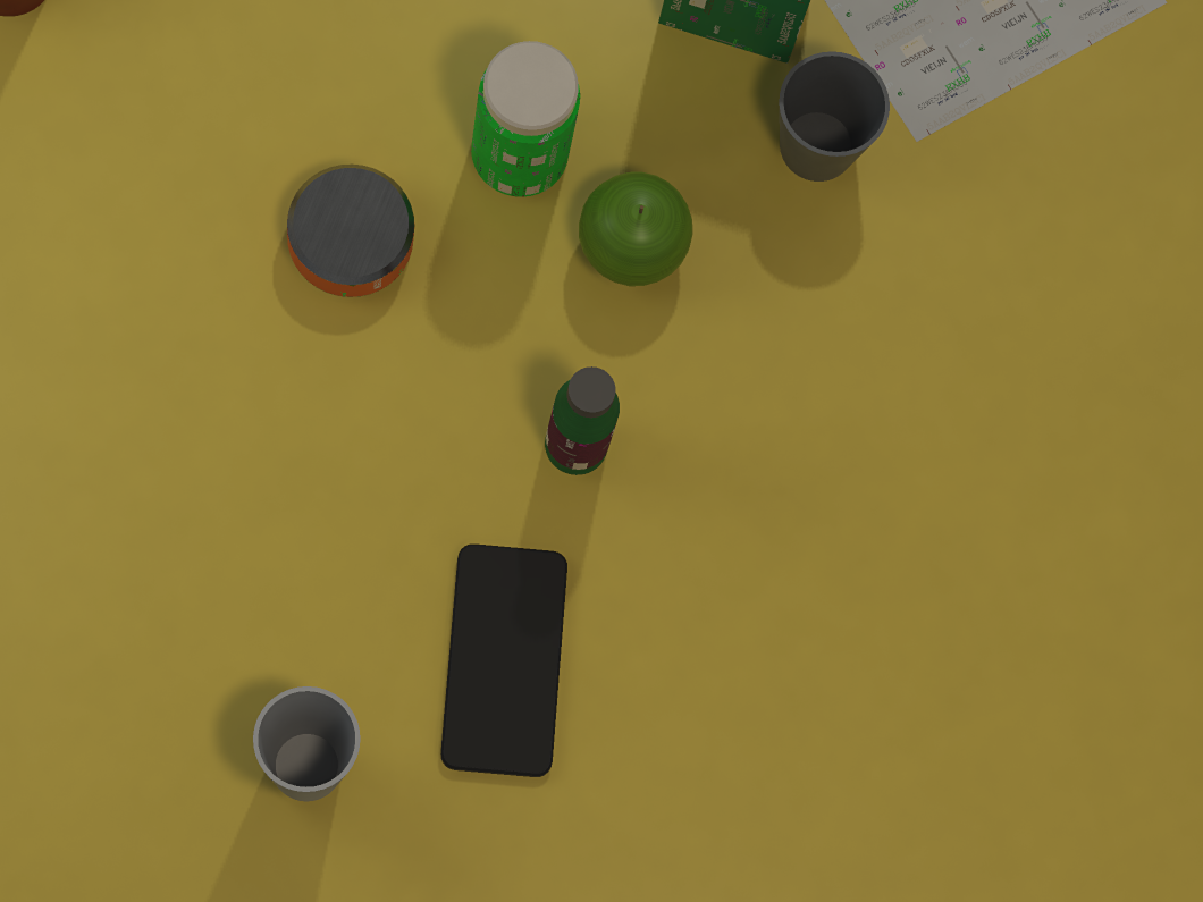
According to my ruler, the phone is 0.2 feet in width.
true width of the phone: 0.2 feet
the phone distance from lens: 6.3 feet
